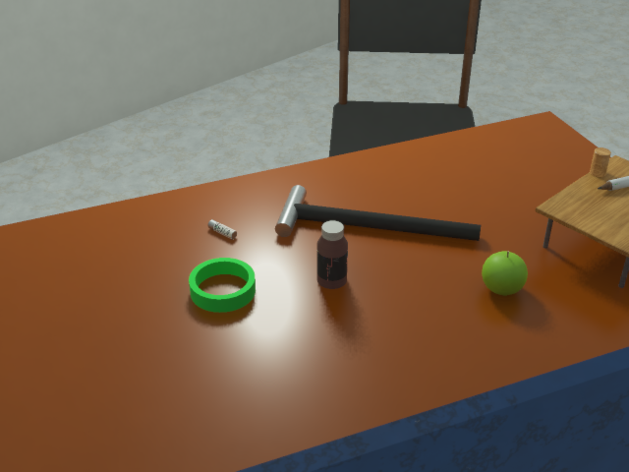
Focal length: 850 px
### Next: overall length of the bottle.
10 cm.

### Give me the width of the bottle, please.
4.1 cm.

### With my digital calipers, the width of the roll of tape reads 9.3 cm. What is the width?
9.3 cm.

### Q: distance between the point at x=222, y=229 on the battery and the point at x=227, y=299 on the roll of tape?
18.4 cm.

